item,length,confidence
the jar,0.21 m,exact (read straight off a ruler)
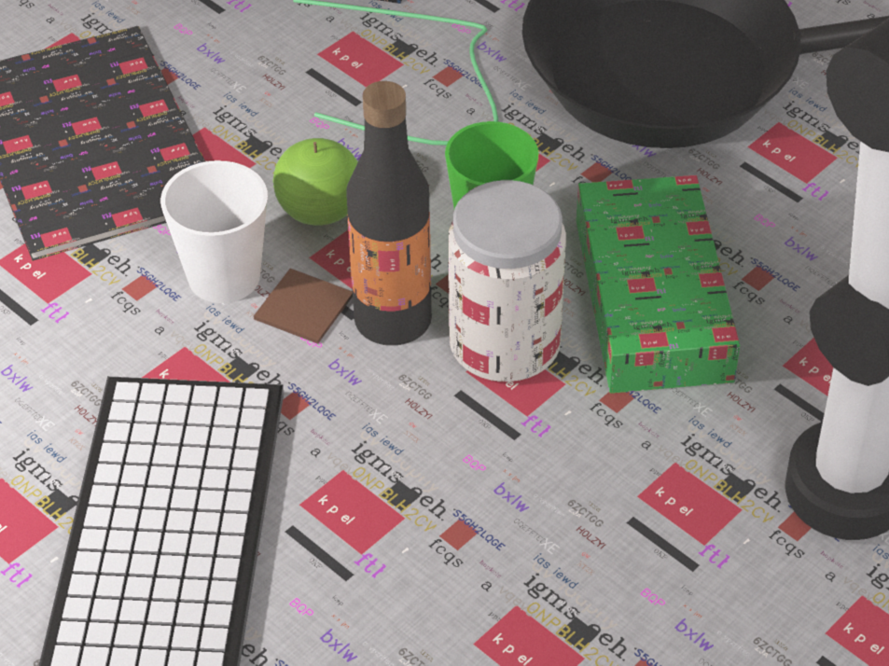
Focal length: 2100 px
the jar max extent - 0.21 m.
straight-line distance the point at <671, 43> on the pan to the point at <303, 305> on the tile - 0.59 m.
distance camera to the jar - 2.04 m.
